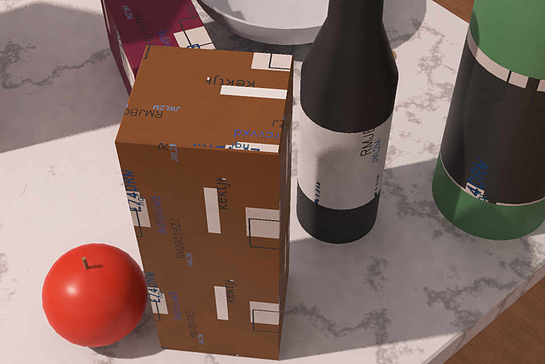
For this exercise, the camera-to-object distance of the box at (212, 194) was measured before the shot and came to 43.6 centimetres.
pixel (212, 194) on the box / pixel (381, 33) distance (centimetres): 16.3
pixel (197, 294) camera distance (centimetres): 51.7
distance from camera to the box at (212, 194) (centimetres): 43.6
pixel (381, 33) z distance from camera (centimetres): 50.9
